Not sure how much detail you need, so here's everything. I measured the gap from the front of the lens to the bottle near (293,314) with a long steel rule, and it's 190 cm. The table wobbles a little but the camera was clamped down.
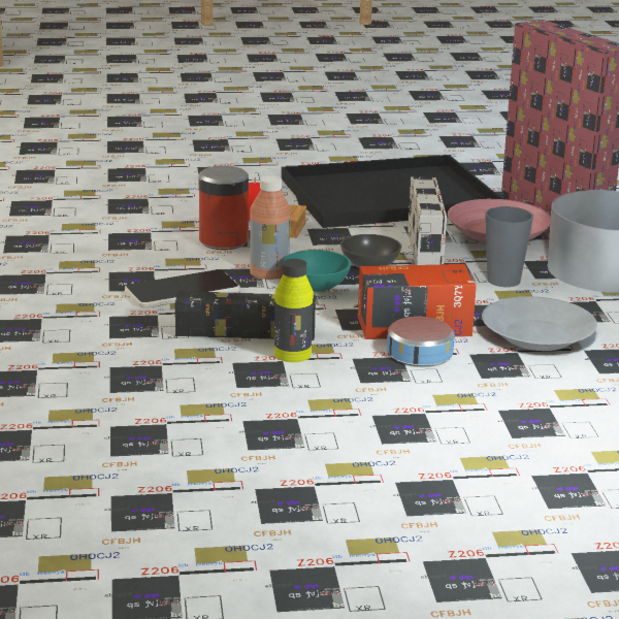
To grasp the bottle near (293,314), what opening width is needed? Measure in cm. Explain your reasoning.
Depth ≈ 190.0 cm (given)
Edge pixels: (274, 310), (312, 310)
Span in pixels = 312 - 274 = 38 px
Focal length ≈ 1470 px
True span = depth × span in pixels / focal length = 190.0 × 38 / 1470 = 4.9 cm
